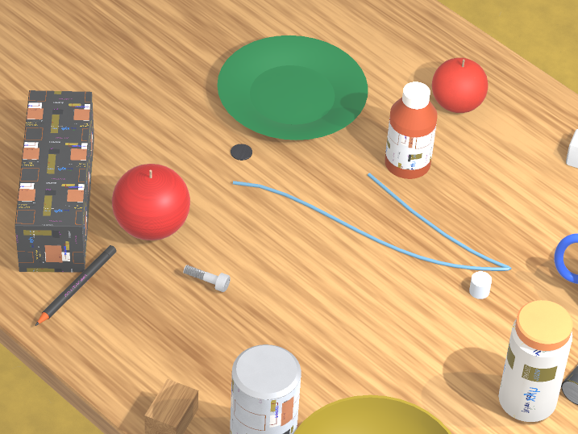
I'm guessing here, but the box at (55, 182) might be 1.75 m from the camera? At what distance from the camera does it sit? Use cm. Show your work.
True span ≈ 7.5 cm
Edge pixels: (19, 179), (90, 184)
Apparent span = √((90 - 19)² + (184 - 179)²) = 71 px
Focal length ≈ 1910 px
Depth = focal length × true span / apparent span = 1910 × 7.5 / 71 = 201.8 cm
